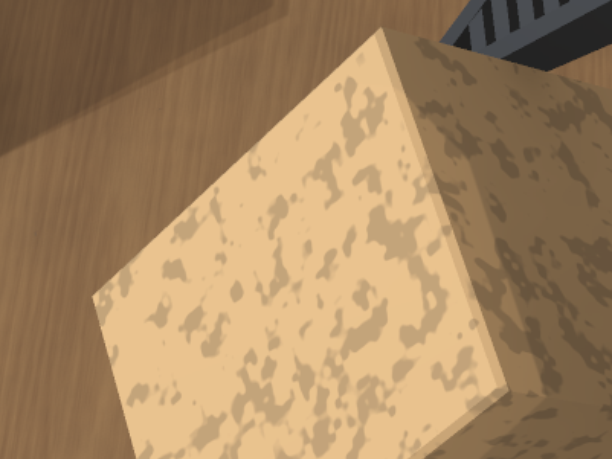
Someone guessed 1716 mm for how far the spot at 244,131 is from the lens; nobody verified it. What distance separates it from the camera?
1610 mm
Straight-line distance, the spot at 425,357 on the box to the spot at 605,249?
33 mm
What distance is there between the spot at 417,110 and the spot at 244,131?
1266 mm
